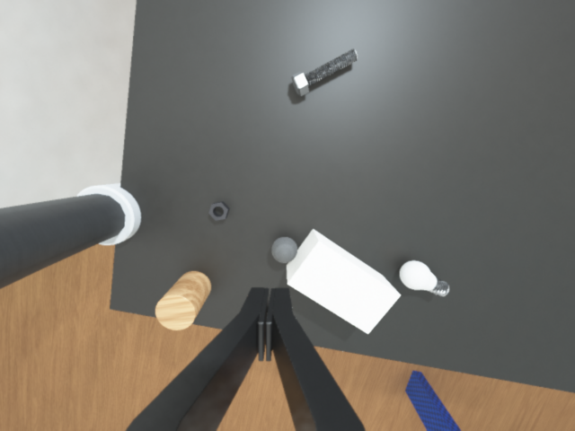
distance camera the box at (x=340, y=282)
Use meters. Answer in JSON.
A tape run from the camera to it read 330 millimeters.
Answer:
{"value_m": 0.33}
